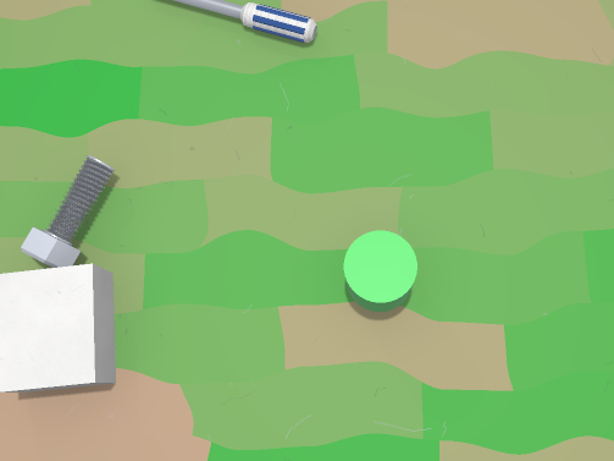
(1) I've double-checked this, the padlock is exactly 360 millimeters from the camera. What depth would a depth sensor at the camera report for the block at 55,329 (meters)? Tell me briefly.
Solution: The camera sees the block at 55,329 at a depth of 0.399 m.
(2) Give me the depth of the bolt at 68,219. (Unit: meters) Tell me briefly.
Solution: The range from the camera to the bolt at 68,219 is 0.426 m.
